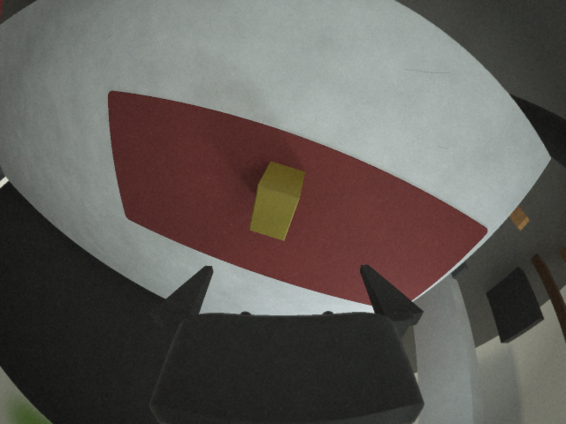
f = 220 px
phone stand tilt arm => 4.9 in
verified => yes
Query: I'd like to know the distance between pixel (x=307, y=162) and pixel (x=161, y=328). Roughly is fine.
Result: 23 in
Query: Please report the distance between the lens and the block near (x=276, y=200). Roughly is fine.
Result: 7 in
